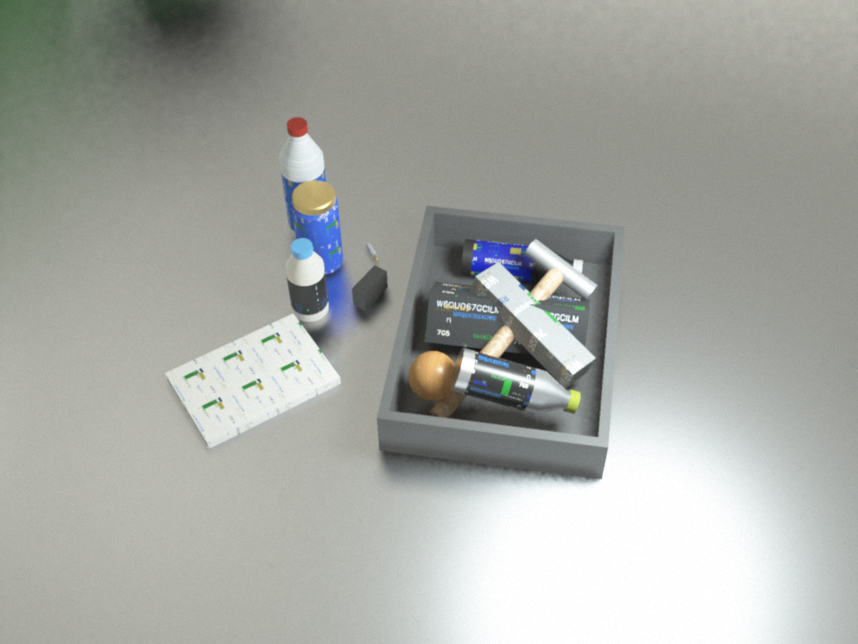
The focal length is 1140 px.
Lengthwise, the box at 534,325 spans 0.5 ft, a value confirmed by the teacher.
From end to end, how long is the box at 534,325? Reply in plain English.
The span of the box at 534,325 along its longest direction is 0.5 ft.

